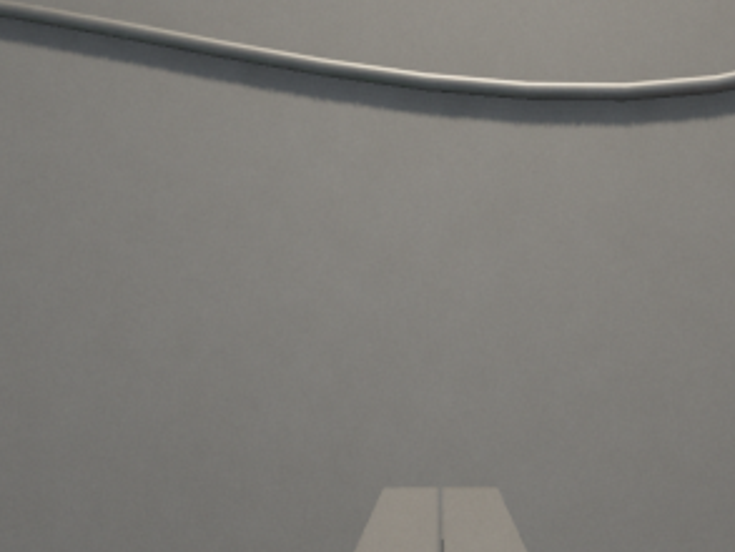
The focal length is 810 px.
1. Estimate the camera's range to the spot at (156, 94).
Approx. 0.24 m.
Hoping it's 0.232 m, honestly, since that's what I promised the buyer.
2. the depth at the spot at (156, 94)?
Approx. 0.24 m.
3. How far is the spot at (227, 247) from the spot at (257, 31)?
Approx. 0.064 m.
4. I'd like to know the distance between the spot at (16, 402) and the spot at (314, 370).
Approx. 0.082 m.
